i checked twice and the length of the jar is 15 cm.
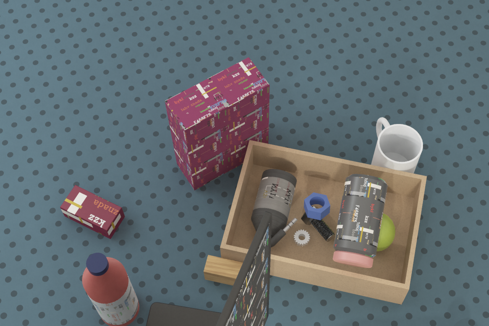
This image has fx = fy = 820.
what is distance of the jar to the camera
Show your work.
True size = 15.0 cm, as given
Edge pixels: (351, 265), (368, 175)
Size in the image = √((368 - 351)² + (265 - 175)²) = 92 px
Distance = focal length · true size / size in the image = 820 · 15.0 / 92 = 133.7 cm
